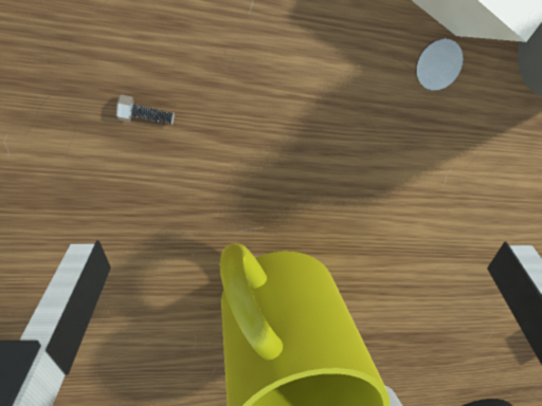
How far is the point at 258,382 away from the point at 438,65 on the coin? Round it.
approx 0.16 m
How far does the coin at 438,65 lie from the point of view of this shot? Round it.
It's roughly 0.17 m from the lens.
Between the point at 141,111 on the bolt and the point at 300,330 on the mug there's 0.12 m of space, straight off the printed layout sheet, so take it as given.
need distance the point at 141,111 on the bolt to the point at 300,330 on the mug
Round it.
The stated value is 0.12 m.
